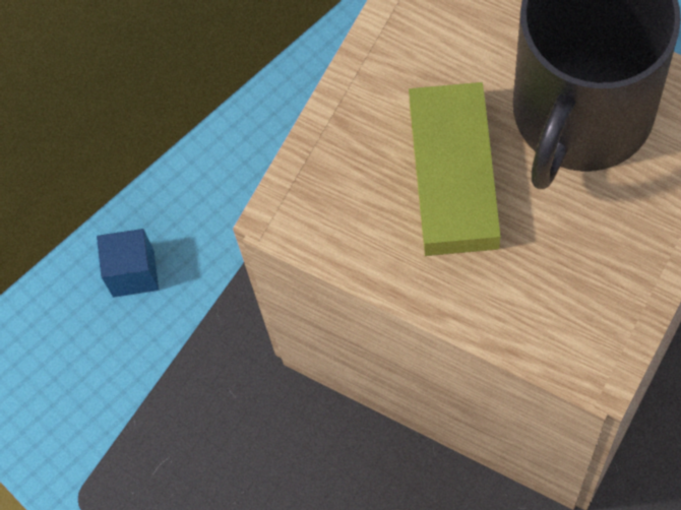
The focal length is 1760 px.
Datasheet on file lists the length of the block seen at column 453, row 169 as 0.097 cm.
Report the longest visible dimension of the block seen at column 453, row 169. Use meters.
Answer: It looks closer to 0.097 meters, so I'd double-check that 0.097 cm.
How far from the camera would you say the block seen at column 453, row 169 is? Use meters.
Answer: 0.984 meters
